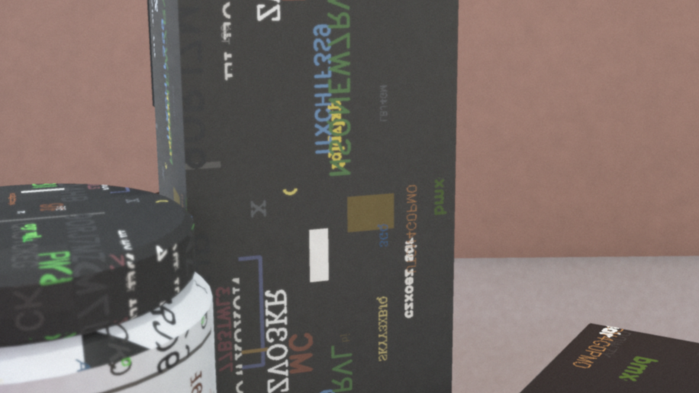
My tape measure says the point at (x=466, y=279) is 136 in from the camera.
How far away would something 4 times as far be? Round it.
544 in
